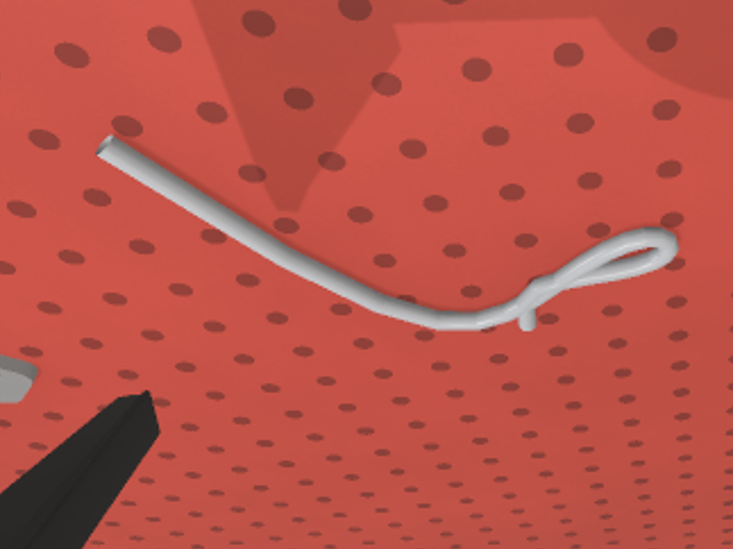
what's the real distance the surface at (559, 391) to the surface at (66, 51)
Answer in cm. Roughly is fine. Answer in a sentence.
It's about 16 cm.

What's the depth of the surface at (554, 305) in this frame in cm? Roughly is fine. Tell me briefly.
About 19 cm from the camera.

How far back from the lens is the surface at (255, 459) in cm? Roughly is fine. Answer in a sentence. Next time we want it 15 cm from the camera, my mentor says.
It's roughly 27 cm from the lens.

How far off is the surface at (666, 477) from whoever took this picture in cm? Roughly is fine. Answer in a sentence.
I'd say 27 cm.

